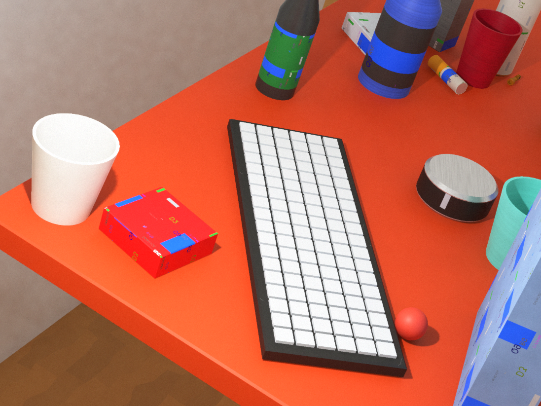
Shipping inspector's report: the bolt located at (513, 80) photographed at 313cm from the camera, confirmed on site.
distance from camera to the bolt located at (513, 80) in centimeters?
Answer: 313
